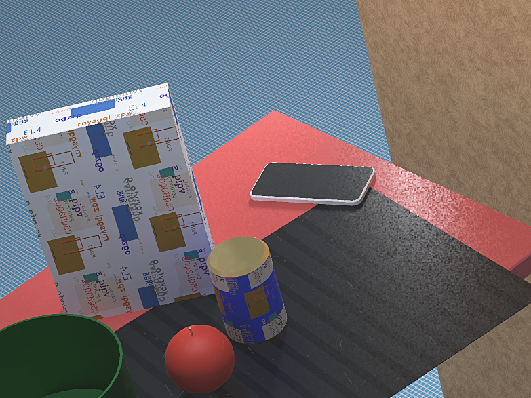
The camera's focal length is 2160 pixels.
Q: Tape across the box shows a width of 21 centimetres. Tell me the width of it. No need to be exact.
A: 21 centimetres.
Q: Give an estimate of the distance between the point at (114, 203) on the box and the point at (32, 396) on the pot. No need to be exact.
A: 26 centimetres.
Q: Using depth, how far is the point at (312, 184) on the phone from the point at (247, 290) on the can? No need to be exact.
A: 33 centimetres.
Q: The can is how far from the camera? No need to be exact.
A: 262 centimetres.
